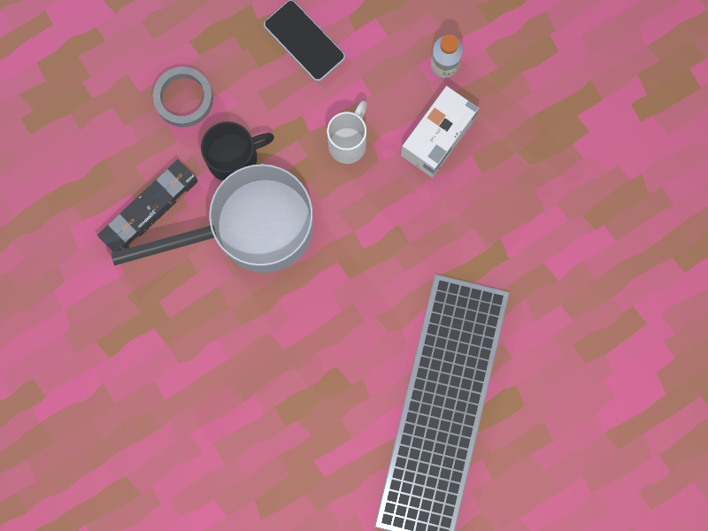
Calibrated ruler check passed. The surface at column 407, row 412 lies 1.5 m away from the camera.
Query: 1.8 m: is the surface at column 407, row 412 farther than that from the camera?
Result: No
